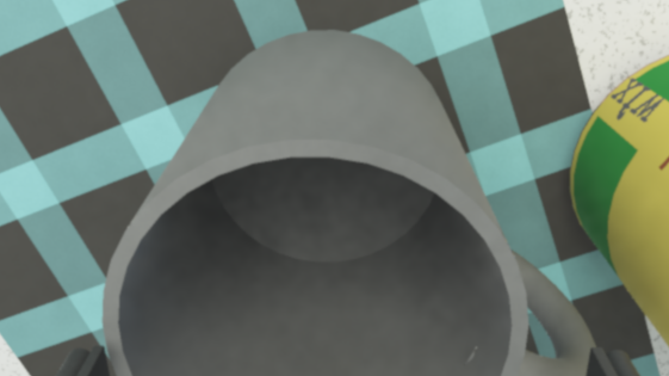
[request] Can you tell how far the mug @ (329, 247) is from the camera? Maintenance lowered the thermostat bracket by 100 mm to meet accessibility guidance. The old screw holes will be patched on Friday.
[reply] 217 mm
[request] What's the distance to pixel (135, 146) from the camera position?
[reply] 207 mm
